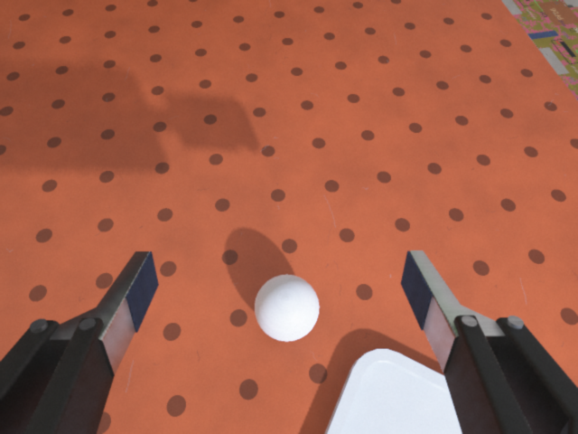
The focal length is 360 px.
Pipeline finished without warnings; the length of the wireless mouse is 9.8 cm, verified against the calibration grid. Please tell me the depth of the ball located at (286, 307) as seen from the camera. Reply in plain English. The depth is 21 cm.
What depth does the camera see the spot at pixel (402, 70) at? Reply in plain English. Looks like 35.9 cm.
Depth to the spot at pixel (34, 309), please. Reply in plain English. Looks like 24.8 cm.
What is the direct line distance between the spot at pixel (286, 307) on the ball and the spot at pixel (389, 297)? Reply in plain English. About 8.5 cm.
